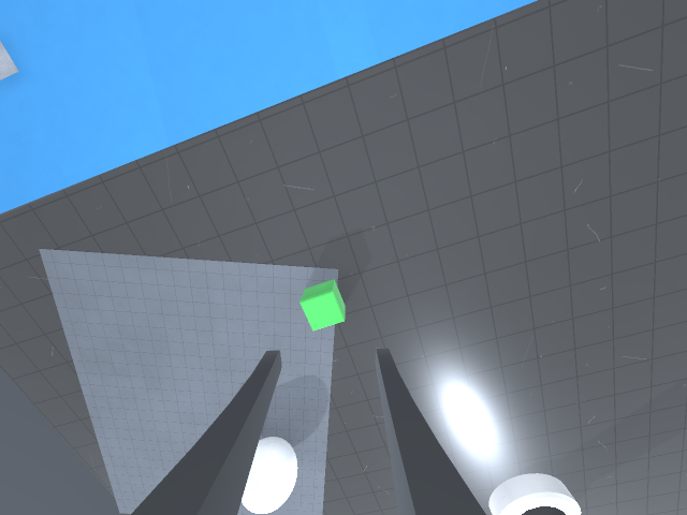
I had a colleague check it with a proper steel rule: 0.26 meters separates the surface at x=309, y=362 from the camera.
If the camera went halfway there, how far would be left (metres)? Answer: 0.13 meters.
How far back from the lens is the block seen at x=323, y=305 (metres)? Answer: 0.21 meters.
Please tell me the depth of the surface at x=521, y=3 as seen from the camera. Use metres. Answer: 0.9 meters.
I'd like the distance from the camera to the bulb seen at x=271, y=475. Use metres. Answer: 0.24 meters.
